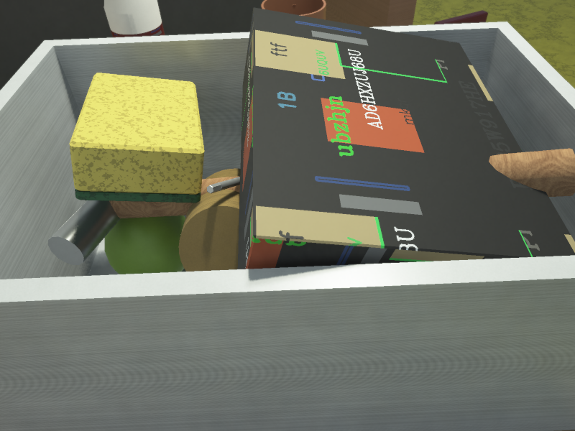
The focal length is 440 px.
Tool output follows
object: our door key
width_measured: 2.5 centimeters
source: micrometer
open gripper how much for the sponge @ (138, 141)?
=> My estimate is 7.3 centimeters.
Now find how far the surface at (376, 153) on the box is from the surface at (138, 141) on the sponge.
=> I'd say 13.8 centimeters.
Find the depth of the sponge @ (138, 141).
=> I'd estimate 26 centimeters.
